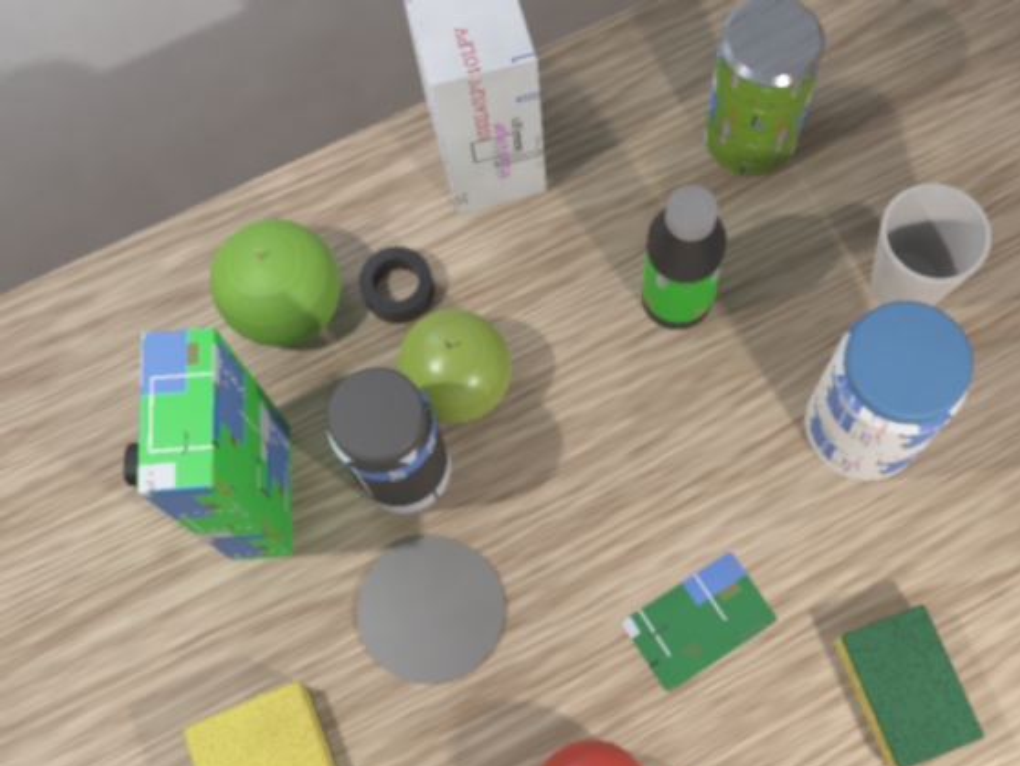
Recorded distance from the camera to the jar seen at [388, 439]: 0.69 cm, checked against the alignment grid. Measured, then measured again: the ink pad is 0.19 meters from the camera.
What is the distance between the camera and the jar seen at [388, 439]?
That 0.69 cm doesn't fit this picture. I'd estimate 0.695 meters.
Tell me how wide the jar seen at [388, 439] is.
0.058 meters
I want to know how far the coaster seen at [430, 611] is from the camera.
0.786 meters
